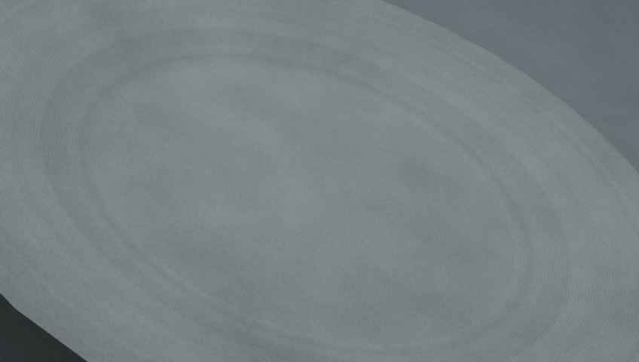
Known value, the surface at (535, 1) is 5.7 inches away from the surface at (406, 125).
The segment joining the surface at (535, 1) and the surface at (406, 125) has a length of 5.7 inches.
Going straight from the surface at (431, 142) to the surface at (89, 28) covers 3.4 inches.
